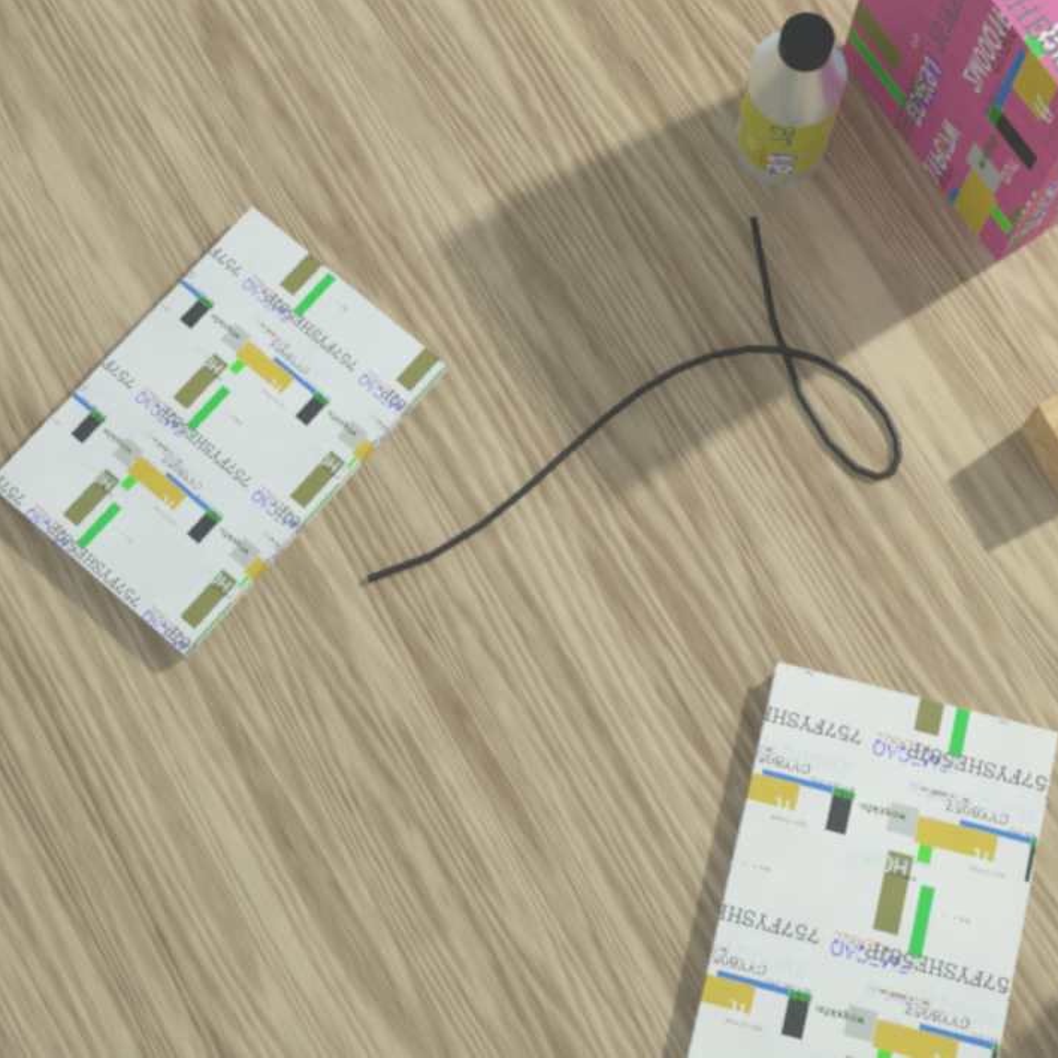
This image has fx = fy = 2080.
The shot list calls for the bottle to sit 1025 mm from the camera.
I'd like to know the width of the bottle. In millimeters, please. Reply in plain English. It measures about 53 mm.
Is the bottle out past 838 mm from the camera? yes
